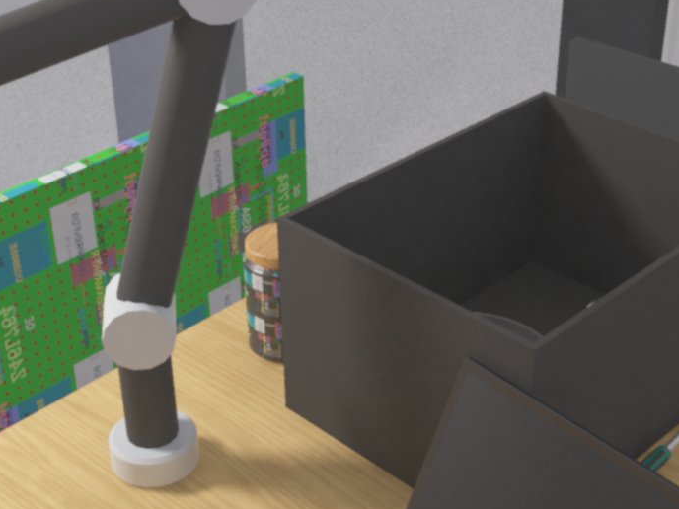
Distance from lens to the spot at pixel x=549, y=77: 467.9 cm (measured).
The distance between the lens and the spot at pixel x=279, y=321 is 151.6 cm.
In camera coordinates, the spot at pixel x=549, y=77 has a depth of 467.9 cm.
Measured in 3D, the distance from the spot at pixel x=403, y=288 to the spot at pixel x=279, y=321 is 31.2 cm.
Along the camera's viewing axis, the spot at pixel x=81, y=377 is 188.8 cm out.
